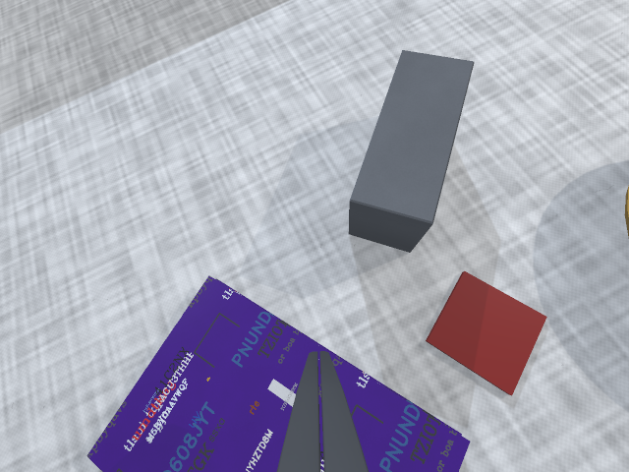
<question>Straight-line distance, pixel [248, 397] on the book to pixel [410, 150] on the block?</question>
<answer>164 mm</answer>
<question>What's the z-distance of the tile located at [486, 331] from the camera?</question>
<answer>167 mm</answer>
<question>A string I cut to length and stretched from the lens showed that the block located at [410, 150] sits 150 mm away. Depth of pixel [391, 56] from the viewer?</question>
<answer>242 mm</answer>
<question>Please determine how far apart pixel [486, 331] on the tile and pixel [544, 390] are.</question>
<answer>40 mm</answer>
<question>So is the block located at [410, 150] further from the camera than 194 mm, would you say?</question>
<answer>Nope</answer>
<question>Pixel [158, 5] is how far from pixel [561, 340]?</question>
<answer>446 mm</answer>
